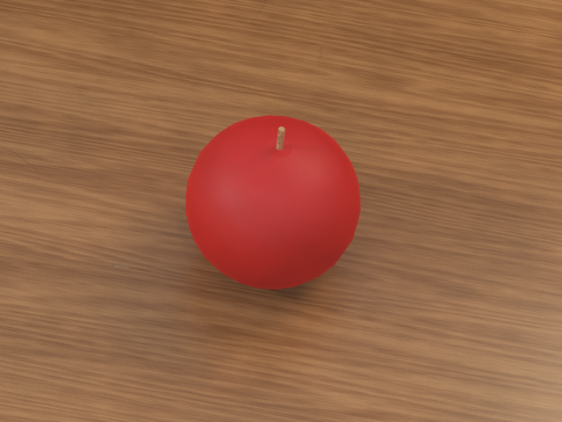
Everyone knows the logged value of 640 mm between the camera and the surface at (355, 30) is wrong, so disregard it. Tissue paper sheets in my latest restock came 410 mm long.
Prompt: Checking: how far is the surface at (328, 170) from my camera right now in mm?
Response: 429 mm

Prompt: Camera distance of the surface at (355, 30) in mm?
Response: 570 mm

